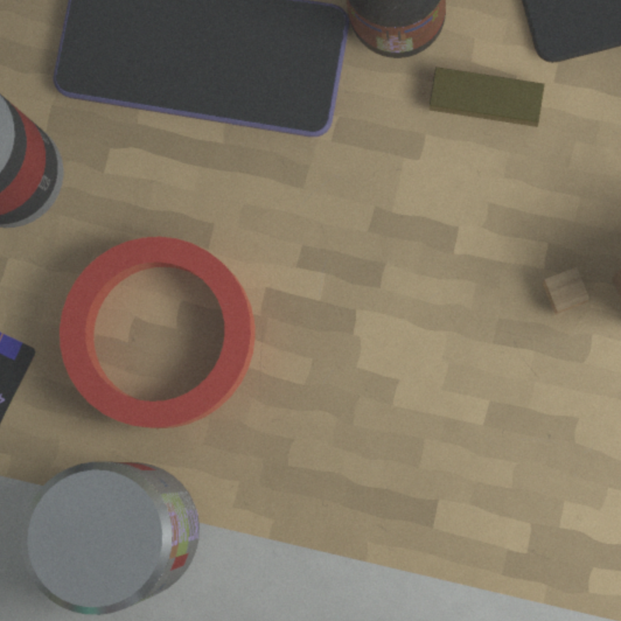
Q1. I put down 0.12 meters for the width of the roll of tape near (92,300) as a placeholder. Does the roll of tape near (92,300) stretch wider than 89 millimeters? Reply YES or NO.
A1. YES.

